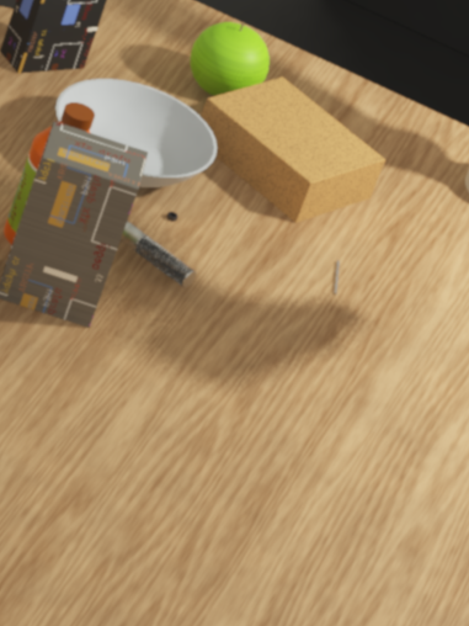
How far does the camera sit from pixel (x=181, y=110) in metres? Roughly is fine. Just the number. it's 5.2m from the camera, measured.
5.2
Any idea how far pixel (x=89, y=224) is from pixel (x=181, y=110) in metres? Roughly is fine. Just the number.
0.5
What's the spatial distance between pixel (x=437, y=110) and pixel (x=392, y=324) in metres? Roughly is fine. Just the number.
2.4
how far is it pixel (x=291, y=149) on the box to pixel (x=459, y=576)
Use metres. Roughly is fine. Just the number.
0.8
